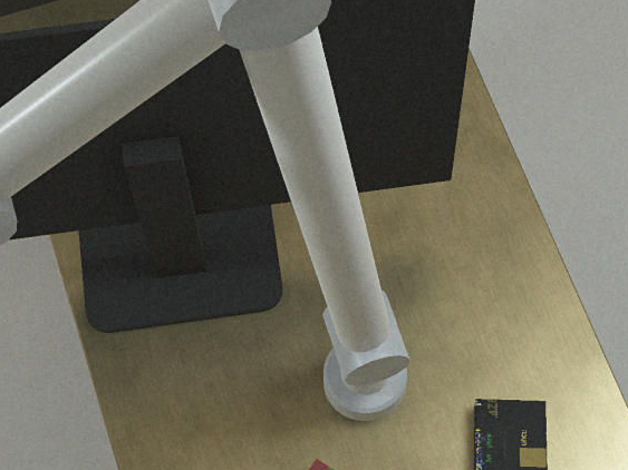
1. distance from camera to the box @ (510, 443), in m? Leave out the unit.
1.58
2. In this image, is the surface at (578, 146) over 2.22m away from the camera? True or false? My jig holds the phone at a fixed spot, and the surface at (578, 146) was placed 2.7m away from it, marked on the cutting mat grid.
True.
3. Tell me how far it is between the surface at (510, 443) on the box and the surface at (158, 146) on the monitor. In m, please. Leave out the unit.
0.49
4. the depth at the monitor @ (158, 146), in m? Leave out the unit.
1.46
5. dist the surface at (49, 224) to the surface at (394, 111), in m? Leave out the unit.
0.39
